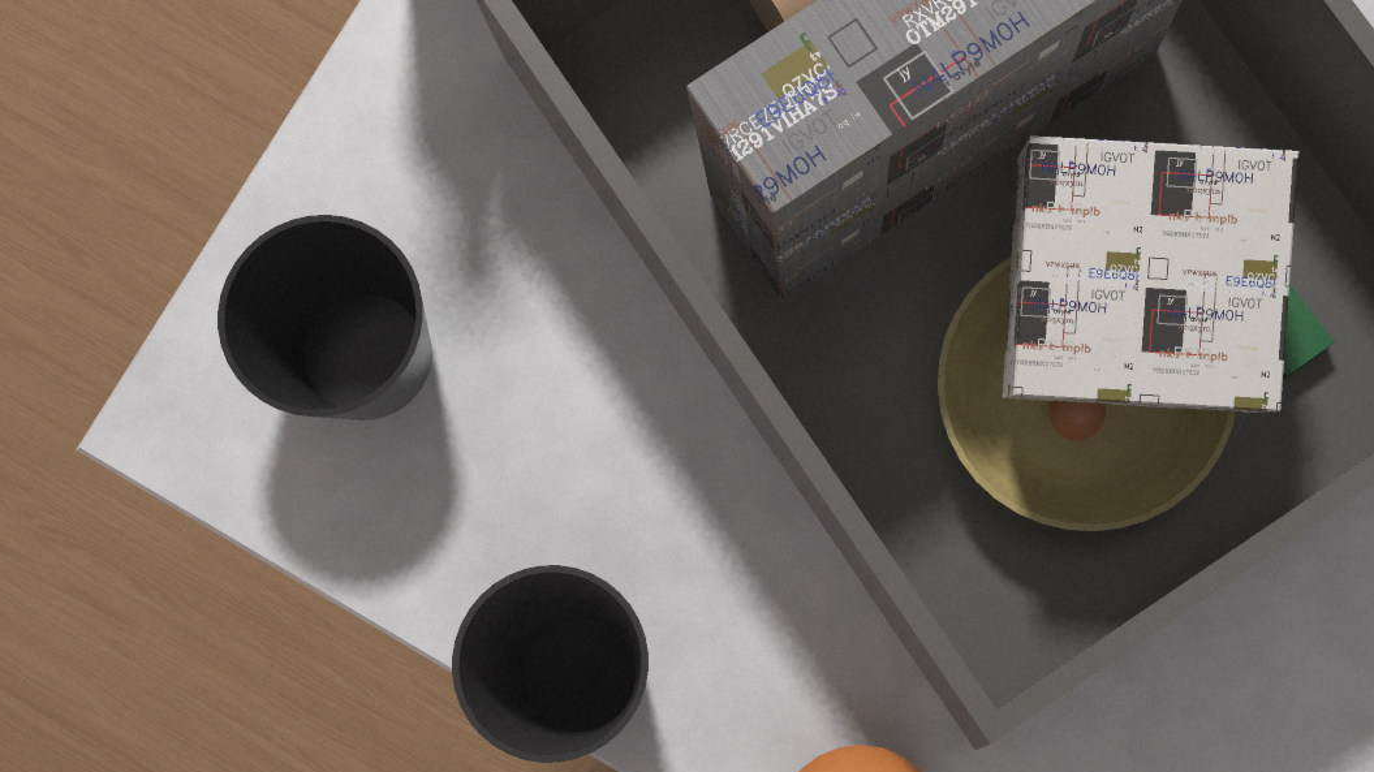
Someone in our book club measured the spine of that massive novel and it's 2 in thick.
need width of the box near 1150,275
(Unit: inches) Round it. 4 in
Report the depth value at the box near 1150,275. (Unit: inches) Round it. 33 in
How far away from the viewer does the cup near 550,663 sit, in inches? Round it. 37 in
